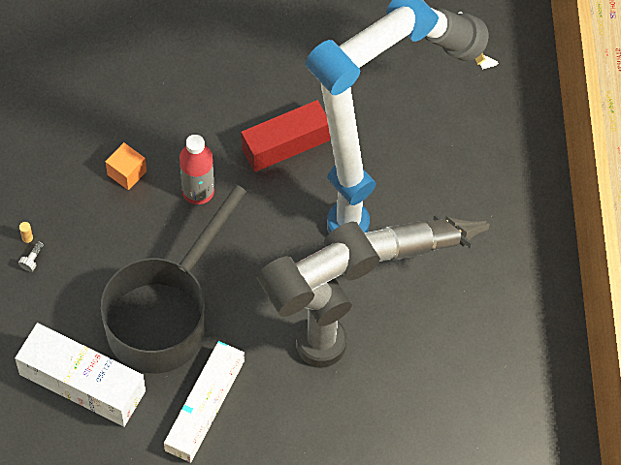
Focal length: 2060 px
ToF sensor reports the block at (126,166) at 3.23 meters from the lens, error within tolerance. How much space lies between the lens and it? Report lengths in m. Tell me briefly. According to the information above, 3.23 meters.
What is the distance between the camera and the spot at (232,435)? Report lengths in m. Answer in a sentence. It's 3.08 meters away.
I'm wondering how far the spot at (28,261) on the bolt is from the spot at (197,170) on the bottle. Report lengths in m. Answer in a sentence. I get 0.3 meters.
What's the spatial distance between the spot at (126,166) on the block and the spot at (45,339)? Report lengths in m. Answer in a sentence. I get 0.33 meters.
